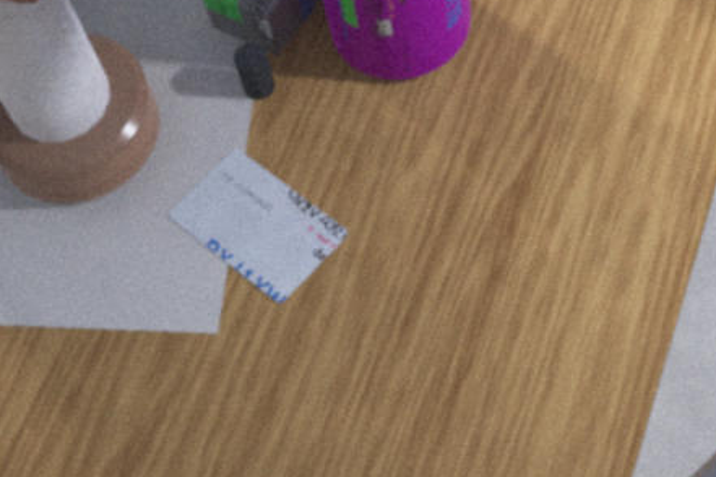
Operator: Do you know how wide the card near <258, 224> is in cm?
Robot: 5.3 centimeters
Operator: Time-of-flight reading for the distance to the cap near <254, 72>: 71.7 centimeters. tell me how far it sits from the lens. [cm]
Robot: 71.7 centimeters
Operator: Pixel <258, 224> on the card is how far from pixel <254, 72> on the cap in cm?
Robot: 8.4 centimeters
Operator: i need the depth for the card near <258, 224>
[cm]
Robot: 70.5 centimeters
